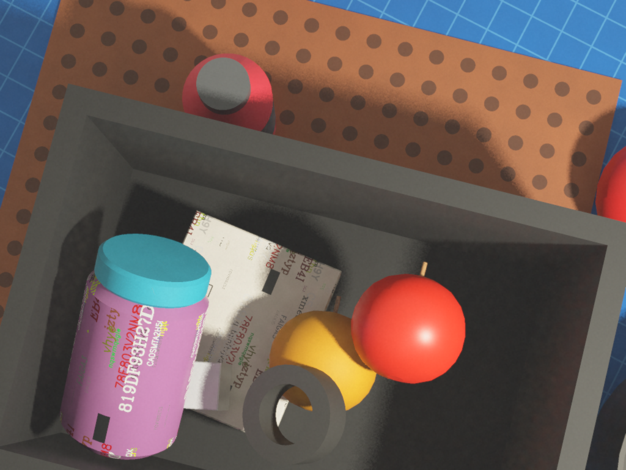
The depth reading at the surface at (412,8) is 82cm.
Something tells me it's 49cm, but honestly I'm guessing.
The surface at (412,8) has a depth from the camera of 82cm.
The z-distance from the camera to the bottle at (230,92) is 70cm.
